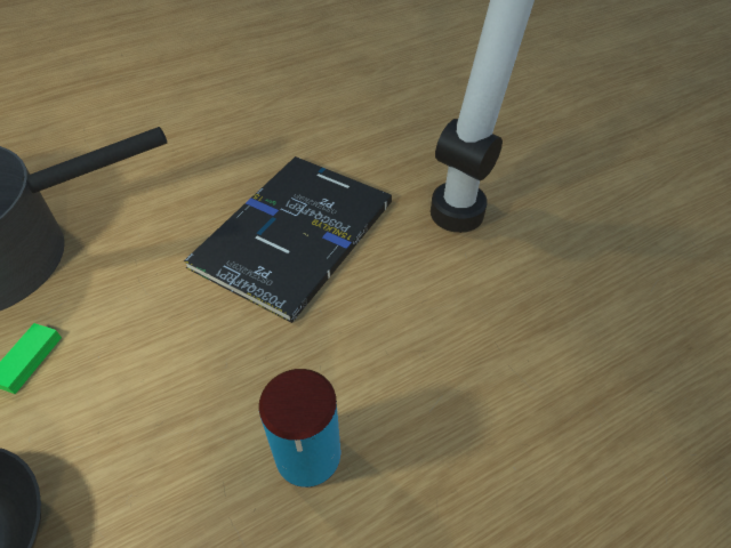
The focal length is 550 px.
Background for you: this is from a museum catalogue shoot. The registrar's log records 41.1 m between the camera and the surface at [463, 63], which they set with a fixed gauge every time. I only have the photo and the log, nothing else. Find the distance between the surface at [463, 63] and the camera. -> That 41.1 m doesn't fit this picture. I'd estimate 41.1 in.
